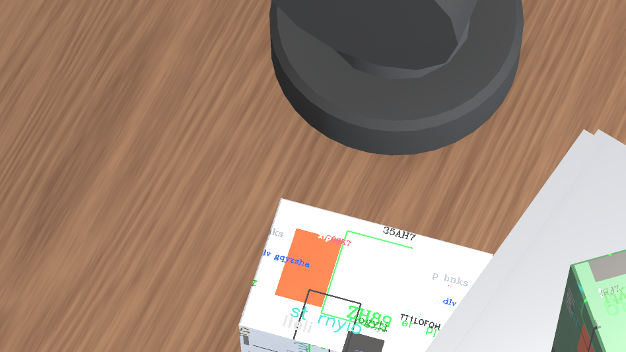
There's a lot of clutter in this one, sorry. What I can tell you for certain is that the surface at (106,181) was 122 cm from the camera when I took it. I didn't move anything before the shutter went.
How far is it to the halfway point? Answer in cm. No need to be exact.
61 cm
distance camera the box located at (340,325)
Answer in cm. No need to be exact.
101 cm
